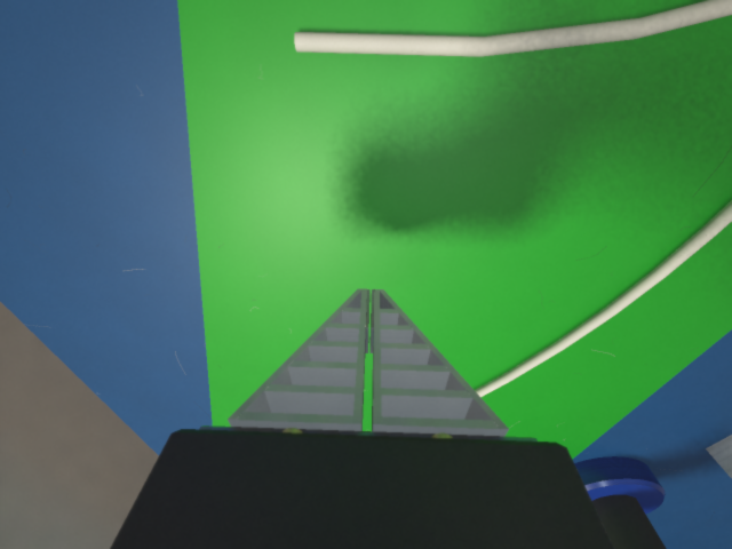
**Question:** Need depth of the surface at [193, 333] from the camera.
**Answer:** Around 21 cm.

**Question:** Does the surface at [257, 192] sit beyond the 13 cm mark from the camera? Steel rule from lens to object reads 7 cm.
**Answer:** No.

